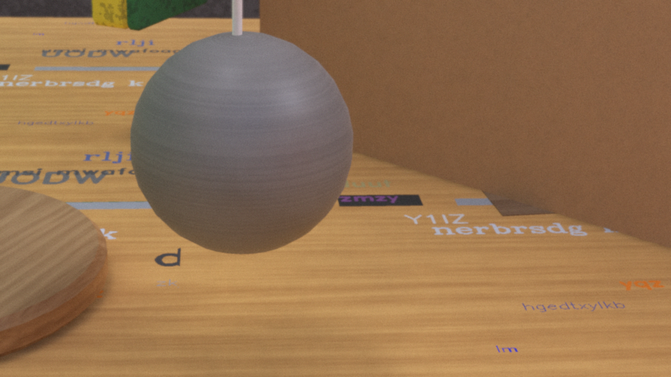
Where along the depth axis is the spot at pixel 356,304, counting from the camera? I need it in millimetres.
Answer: Around 420 millimetres.
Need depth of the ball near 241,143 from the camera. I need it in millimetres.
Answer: Around 318 millimetres.
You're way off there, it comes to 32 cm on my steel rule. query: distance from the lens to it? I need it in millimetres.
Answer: 320 millimetres.
